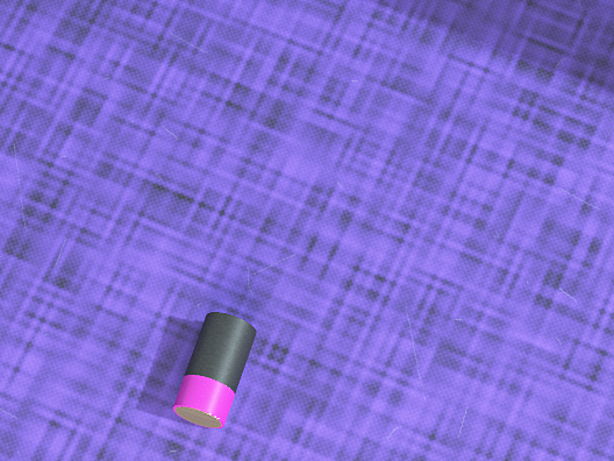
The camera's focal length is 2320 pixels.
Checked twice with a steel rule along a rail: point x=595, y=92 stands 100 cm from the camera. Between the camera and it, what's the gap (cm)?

100

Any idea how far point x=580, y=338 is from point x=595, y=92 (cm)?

11.3

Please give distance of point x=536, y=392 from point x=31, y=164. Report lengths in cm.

23.4

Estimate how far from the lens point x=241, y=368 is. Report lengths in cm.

93.7

